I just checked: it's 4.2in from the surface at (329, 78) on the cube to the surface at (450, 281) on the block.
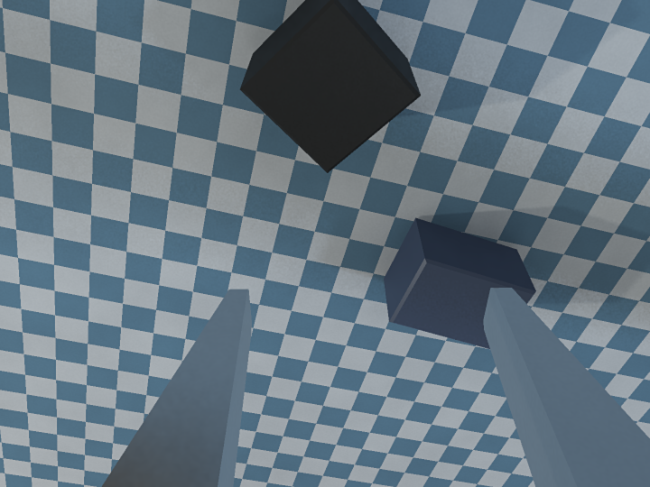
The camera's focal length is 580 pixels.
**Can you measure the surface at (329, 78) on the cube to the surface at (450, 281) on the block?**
4.2in

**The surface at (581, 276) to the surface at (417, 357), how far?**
3.8in

